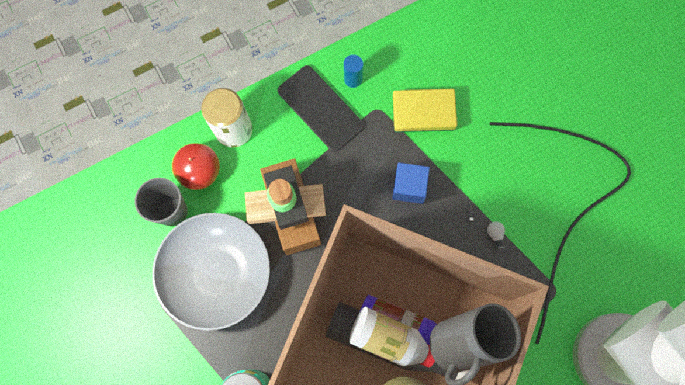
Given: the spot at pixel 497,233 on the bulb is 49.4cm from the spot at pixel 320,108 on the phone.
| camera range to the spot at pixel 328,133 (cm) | 160.9 |
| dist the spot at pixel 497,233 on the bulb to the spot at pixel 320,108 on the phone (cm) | 49.4 |
